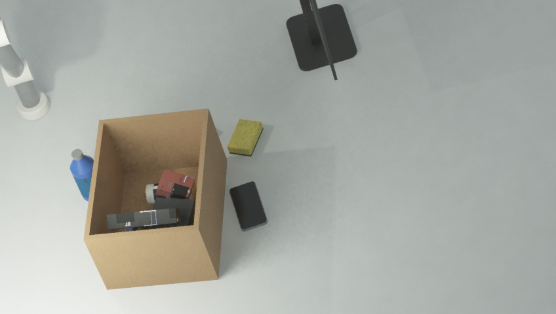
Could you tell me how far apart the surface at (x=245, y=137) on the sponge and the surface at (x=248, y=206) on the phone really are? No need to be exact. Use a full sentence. Between the surface at (x=245, y=137) on the sponge and the surface at (x=248, y=206) on the phone, the distance is 22 cm.
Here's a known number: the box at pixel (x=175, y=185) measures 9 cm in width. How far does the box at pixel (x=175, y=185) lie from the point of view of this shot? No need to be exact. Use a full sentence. Measured from the camera, the box at pixel (x=175, y=185) is 516 cm away.
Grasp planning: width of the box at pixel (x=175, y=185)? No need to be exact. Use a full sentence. The box at pixel (x=175, y=185) has a width of 9 cm.
